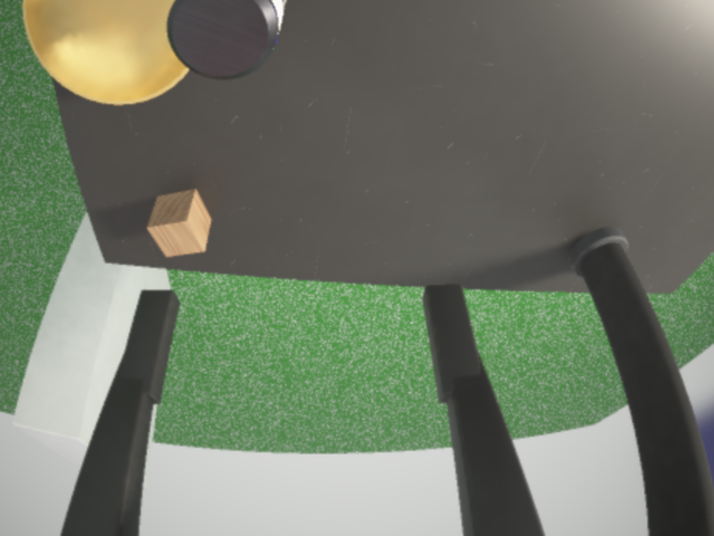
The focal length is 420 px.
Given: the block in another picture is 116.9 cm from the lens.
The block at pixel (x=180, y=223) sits 37.6 cm from the camera.
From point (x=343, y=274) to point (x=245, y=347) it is 183.2 cm.
